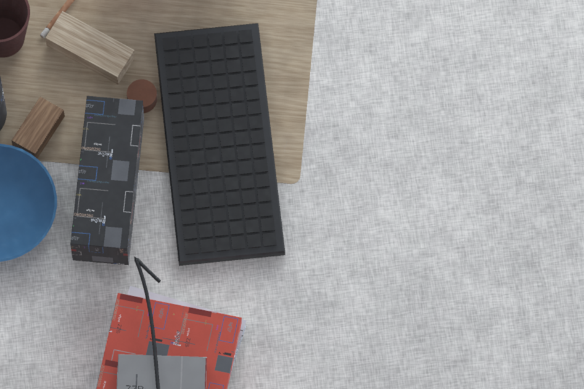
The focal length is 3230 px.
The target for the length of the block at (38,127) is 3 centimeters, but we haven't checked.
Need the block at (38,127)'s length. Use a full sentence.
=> The true length of the block at (38,127), not its pixel size, is 7 centimeters.
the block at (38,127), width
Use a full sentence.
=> In reality, the block at (38,127) is 4 centimeters wide.
